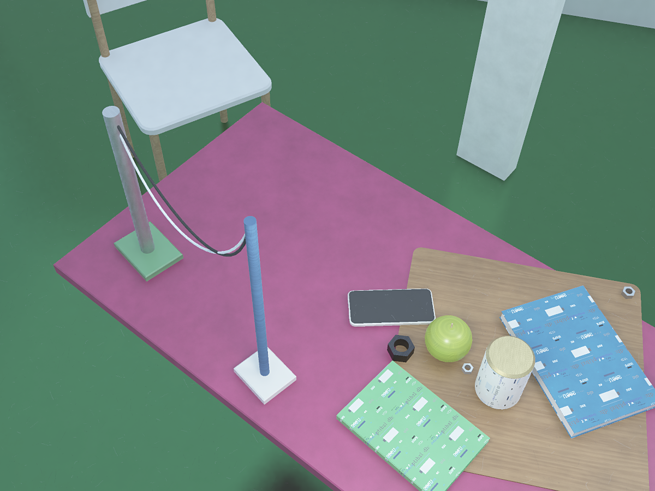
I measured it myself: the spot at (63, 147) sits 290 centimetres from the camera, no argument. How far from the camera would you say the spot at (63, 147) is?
290 centimetres
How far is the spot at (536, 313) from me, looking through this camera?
approximately 132.3 centimetres
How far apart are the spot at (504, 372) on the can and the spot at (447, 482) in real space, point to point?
approximately 18.2 centimetres
